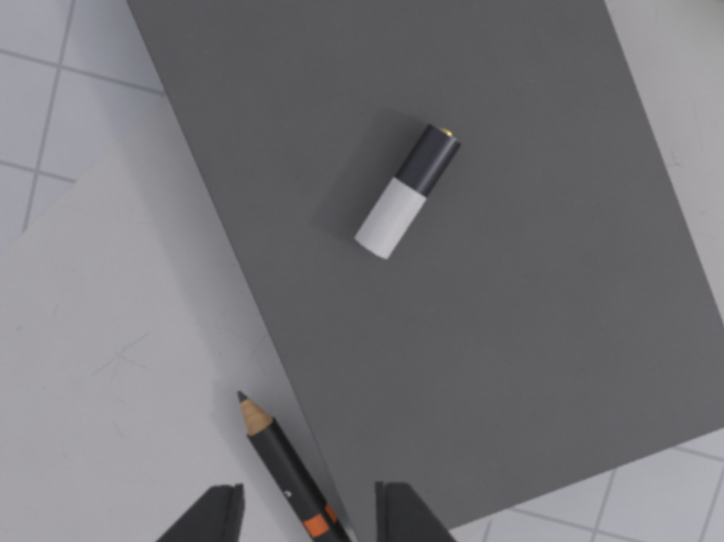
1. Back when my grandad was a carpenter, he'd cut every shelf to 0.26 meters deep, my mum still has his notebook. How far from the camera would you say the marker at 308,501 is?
0.338 meters
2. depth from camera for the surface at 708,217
0.331 meters
